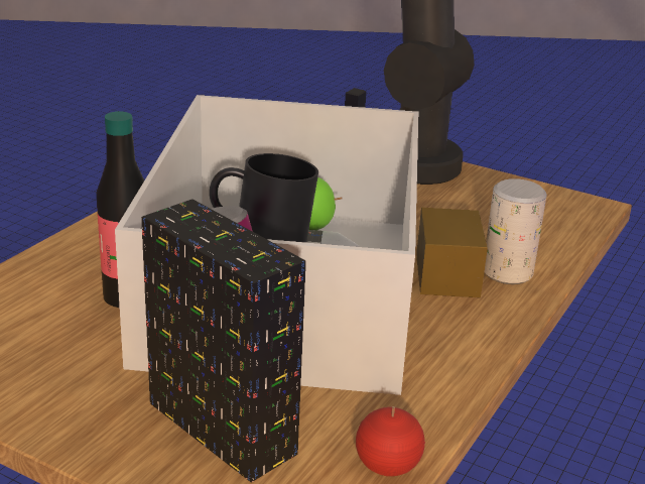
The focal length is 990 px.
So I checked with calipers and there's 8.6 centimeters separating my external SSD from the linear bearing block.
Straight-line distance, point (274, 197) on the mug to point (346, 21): 367.7 centimeters.
